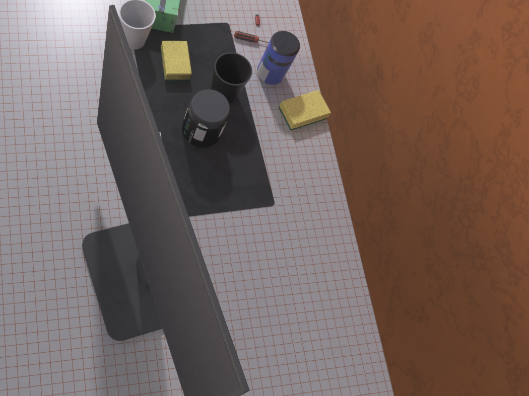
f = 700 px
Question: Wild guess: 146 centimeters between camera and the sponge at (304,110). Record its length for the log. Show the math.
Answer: Distance: about 155.7 cm
Opposite edges: (283, 116), (325, 103)
Size in the image = sqrt((325 - 283)^2 + (116 - 103)^2) = 44 px
Actual size = distance * size in the image / focal length = 155.7 * 44 / 700 = 9.8 cm
